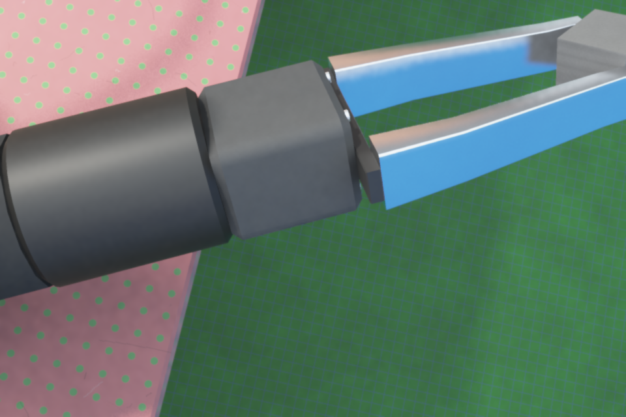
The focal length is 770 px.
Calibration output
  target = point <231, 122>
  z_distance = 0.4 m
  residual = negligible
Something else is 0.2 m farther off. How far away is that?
0.6 m
